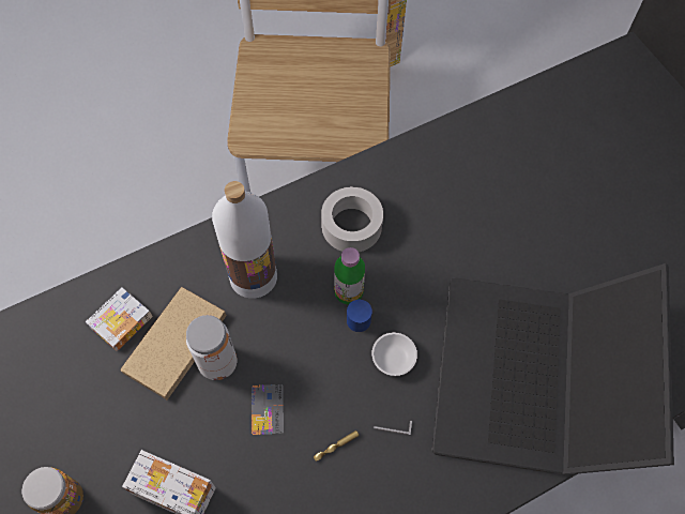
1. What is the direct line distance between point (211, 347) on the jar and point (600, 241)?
0.76 m
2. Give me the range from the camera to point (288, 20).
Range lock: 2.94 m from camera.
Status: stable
2.94 m
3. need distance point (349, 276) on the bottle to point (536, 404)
0.39 m
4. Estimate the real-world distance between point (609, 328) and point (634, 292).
0.07 m
